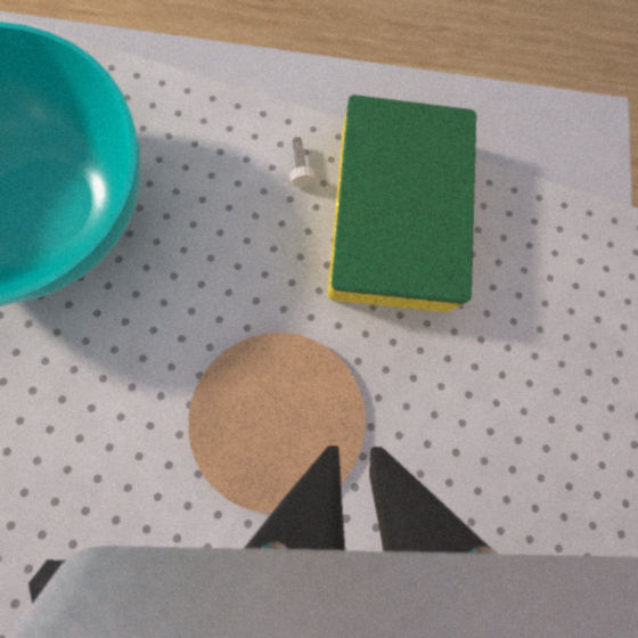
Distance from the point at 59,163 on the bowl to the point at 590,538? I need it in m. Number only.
0.37

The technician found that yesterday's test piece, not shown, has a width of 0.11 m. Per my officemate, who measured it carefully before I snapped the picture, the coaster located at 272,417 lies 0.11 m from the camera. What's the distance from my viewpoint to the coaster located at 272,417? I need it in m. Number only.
0.11

